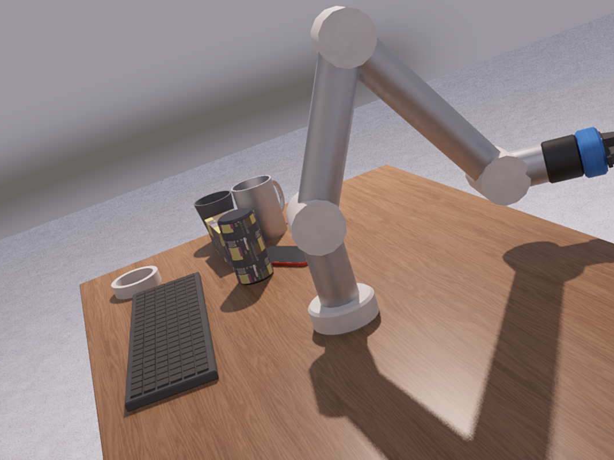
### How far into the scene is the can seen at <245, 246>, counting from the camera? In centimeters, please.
134.8 centimeters

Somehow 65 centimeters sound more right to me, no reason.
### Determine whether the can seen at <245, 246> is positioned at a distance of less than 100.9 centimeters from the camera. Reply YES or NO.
NO

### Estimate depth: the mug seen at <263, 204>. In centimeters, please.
155.5 centimeters

